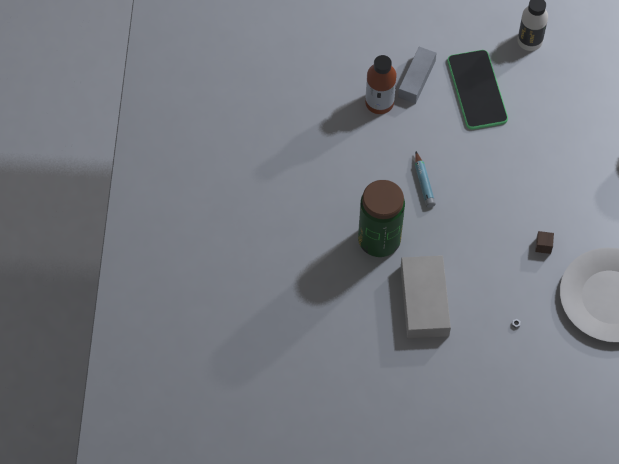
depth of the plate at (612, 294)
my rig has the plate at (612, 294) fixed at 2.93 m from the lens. 2.93 m
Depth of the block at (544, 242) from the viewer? 2.95 m
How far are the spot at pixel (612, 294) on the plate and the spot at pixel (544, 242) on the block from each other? 0.14 m
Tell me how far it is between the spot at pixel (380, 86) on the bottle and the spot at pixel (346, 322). 0.42 m
